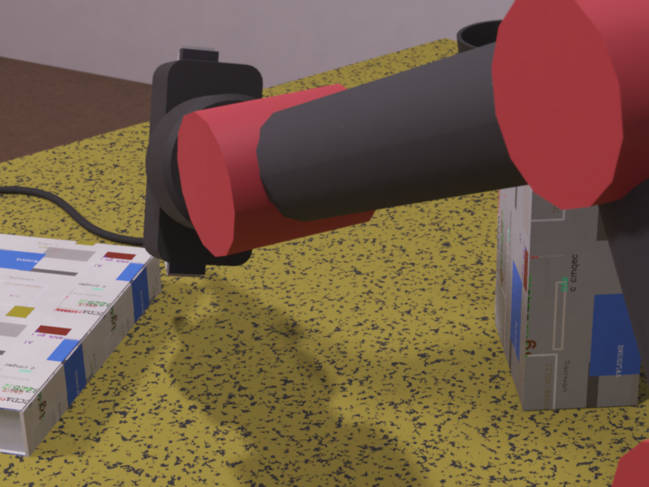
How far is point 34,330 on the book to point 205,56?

17.7 cm

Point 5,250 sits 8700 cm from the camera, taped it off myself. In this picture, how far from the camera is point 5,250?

8700 cm can't be right. It looks like about 87.5 cm.

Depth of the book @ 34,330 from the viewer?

78.2 cm

